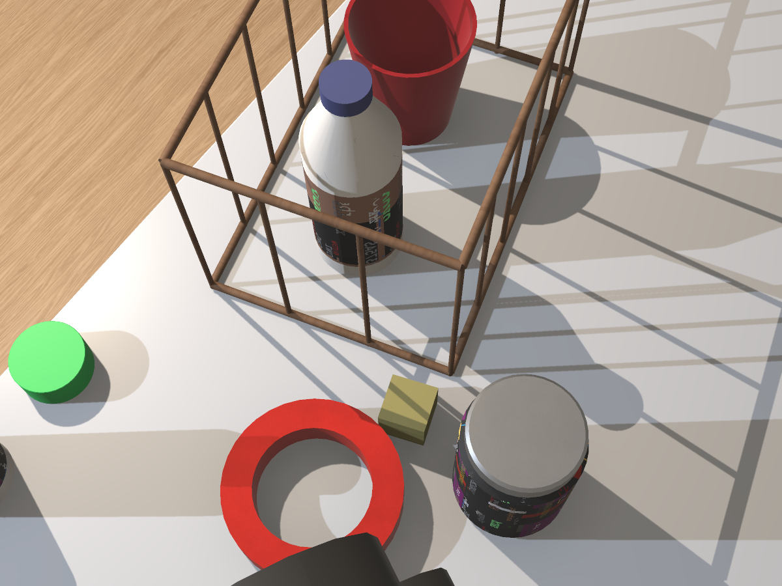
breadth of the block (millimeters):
33
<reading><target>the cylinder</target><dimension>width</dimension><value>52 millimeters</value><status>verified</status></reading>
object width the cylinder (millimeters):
52
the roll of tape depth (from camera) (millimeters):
634
